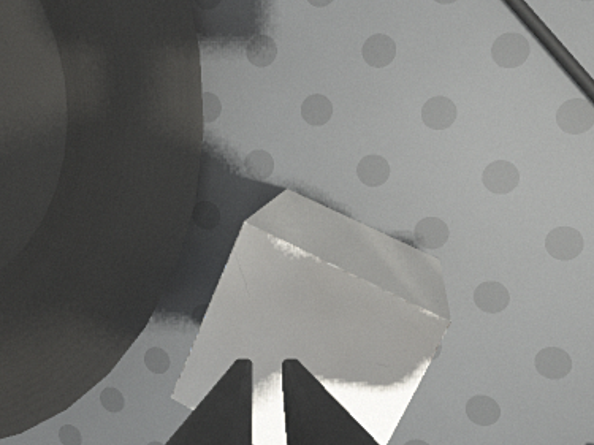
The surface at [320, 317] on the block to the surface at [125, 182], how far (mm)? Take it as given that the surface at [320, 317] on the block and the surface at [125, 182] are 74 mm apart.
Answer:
74
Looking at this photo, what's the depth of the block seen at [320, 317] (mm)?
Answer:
122
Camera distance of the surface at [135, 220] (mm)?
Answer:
162
